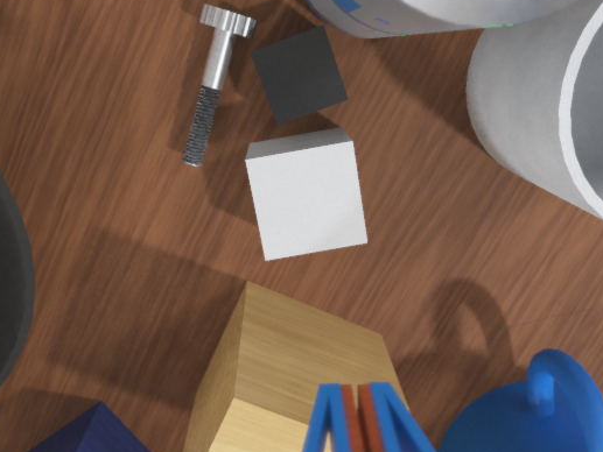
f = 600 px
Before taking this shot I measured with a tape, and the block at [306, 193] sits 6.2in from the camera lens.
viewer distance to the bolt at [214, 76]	6.5in
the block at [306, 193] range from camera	6.2in
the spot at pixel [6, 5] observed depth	6.6in
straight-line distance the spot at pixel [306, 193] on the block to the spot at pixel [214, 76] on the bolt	1.7in
